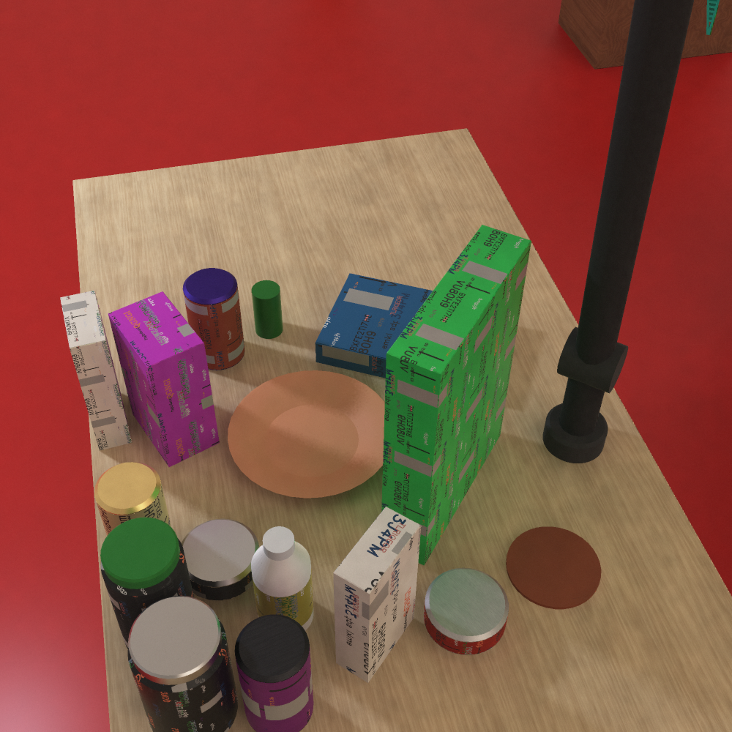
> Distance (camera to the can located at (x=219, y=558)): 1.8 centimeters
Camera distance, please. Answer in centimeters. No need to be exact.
Roughly 104 centimeters. The 1.8 centimeters figure must have the wrong number or unit.
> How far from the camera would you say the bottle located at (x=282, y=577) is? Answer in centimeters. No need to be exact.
95 centimeters
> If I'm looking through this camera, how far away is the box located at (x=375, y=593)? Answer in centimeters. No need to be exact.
88 centimeters
